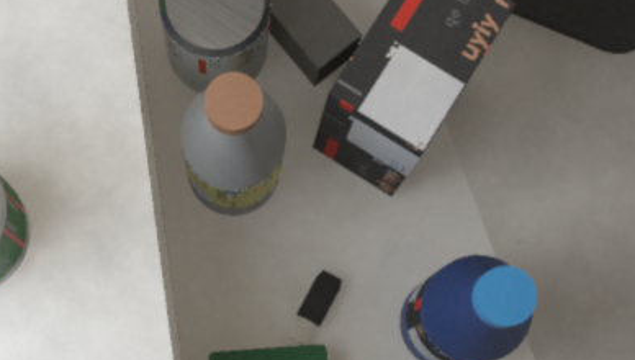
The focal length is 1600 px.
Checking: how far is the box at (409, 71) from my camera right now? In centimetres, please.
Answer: 87.5 cm
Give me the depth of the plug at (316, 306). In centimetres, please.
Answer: 101.7 cm
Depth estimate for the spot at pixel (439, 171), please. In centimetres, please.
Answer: 104.8 cm
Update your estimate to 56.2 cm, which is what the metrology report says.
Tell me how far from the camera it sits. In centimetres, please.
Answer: 56.2 cm
